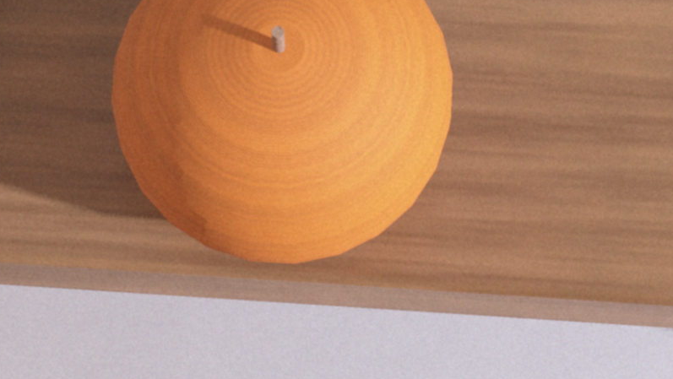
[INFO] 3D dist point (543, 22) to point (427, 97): 6.9 cm
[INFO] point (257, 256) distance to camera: 50.7 cm
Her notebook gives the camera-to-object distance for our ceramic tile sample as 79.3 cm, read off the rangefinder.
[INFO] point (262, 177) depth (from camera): 48.5 cm
